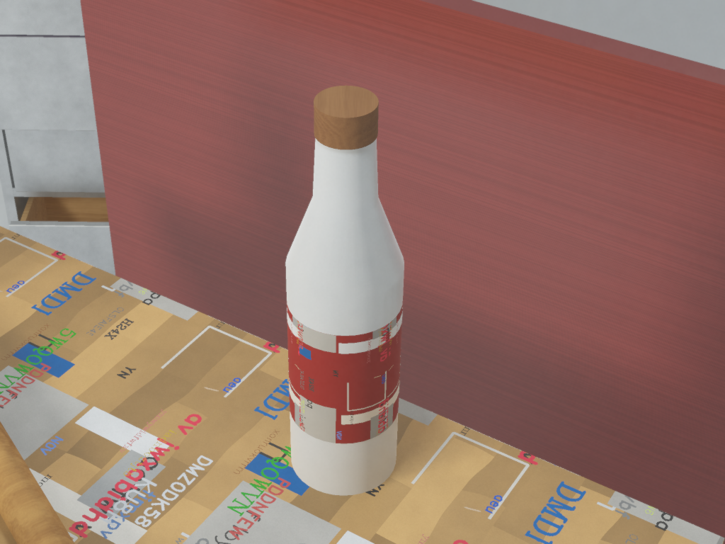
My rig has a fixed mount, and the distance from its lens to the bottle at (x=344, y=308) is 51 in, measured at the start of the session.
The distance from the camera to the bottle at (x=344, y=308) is 51 in.
